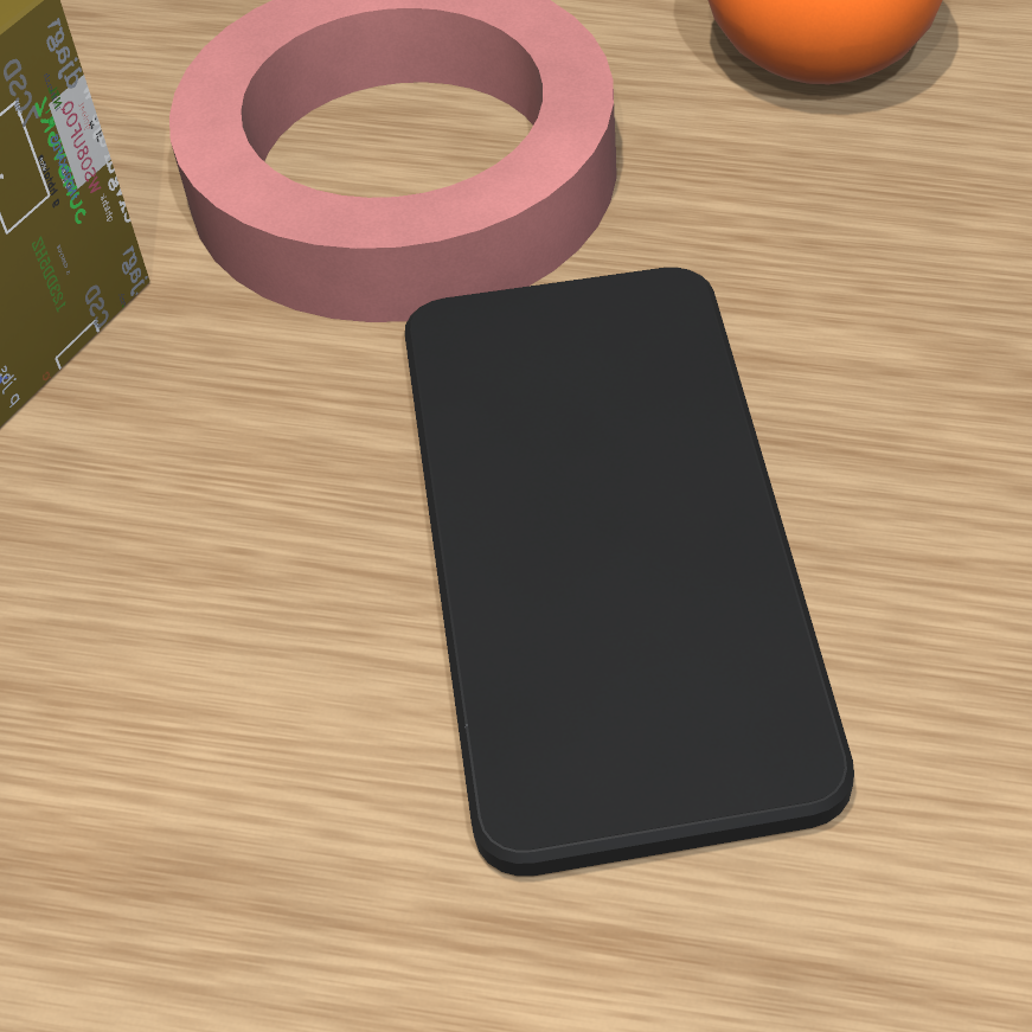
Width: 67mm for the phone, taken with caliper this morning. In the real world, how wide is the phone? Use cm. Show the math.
True size = 6.7 cm (given)
So the width is 6.7 cm.
